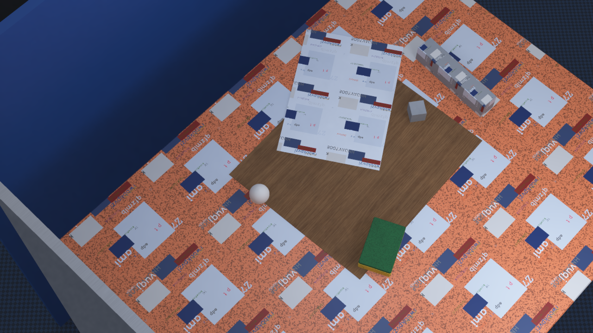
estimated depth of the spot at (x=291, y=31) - 2.67 meters
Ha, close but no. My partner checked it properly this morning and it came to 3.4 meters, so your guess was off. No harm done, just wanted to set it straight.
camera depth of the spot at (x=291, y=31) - 3.4 meters
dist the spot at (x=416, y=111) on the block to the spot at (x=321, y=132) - 0.25 meters
